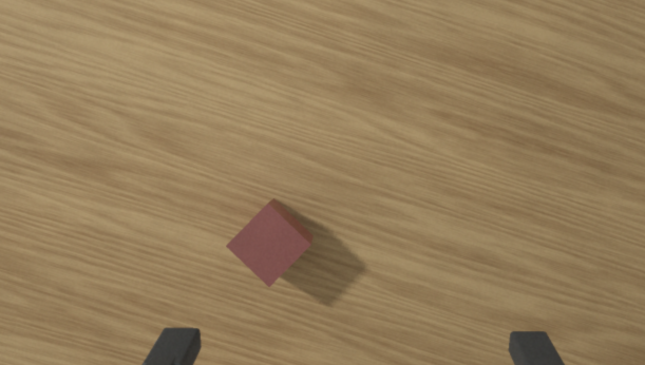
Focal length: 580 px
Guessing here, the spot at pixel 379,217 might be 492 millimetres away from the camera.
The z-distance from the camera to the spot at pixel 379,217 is 359 millimetres.
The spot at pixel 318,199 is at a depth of 360 millimetres.
